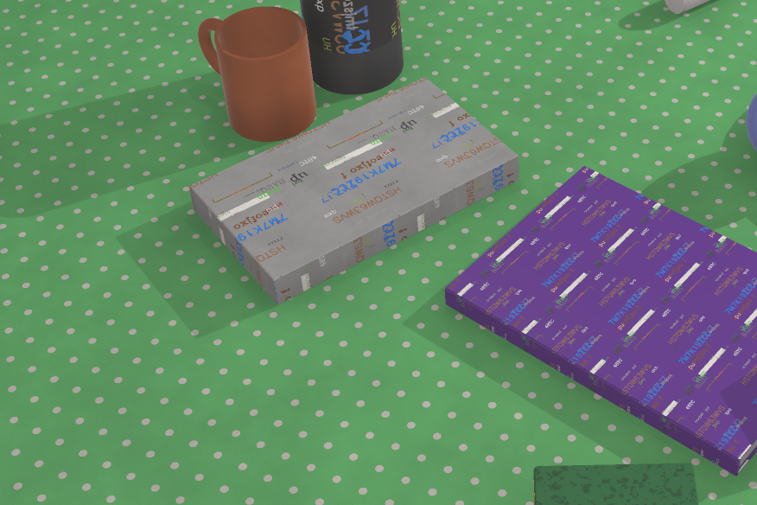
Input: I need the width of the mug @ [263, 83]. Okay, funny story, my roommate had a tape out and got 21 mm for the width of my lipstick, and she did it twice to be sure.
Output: ~67 mm
